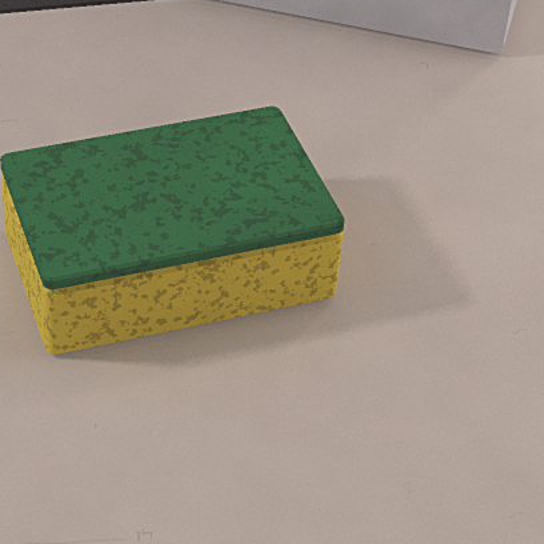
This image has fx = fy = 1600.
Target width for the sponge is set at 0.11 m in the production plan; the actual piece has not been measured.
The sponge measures 0.082 m across.
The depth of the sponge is 0.581 m.
